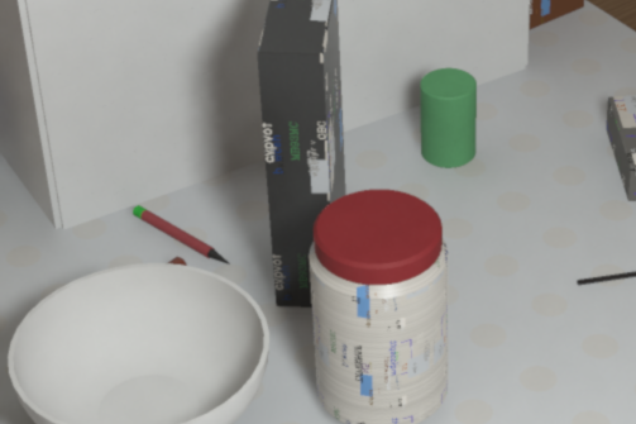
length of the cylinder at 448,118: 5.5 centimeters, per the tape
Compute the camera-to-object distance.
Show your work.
Real span = 5.5 cm (from the question)
Edges: (448, 68), (448, 167)
Span in the image = 167 - 68 = 99 px
Focal length ≈ 1850 px
Depth = focal length · real span / span in the image = 1850 · 5.5 / 99 = 102.8 cm
